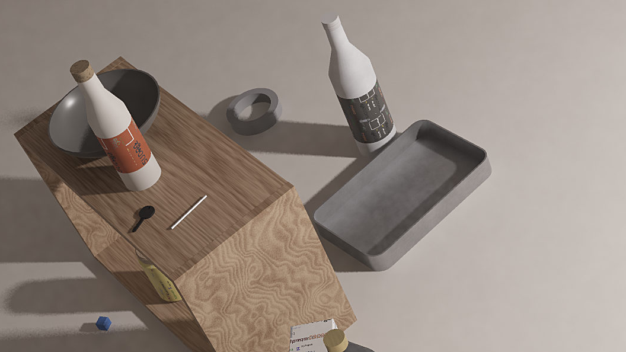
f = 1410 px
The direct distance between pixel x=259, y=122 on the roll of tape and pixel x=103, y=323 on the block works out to 0.5m.
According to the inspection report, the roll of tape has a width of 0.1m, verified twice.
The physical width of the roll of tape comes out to 0.1m.
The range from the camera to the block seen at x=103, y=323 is 2.38m.
